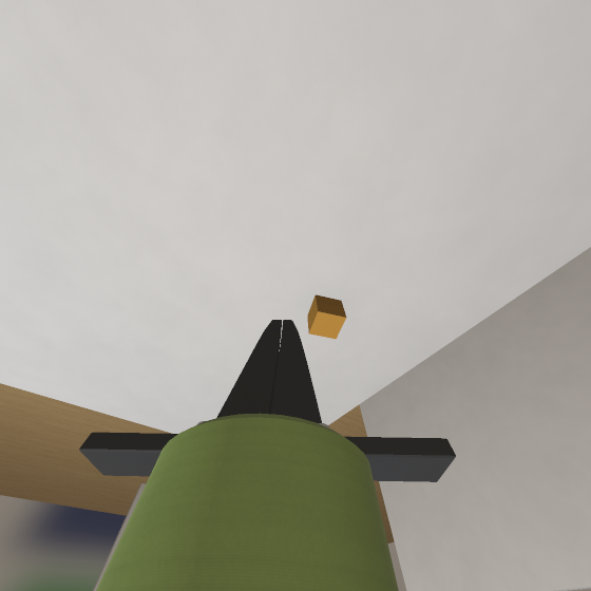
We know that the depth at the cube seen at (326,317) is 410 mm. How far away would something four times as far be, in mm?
1640 mm
